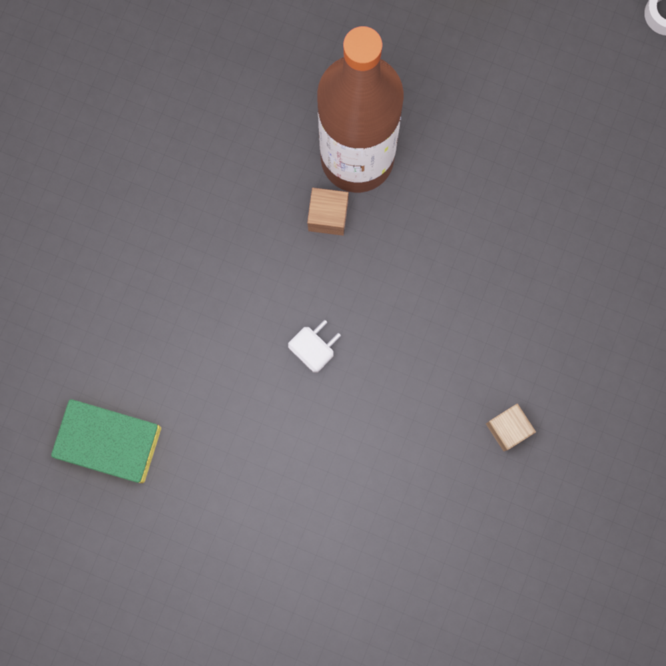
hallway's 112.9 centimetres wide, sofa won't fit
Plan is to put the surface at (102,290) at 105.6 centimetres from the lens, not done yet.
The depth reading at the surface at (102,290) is 123.1 centimetres.
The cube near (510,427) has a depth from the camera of 117.5 centimetres.
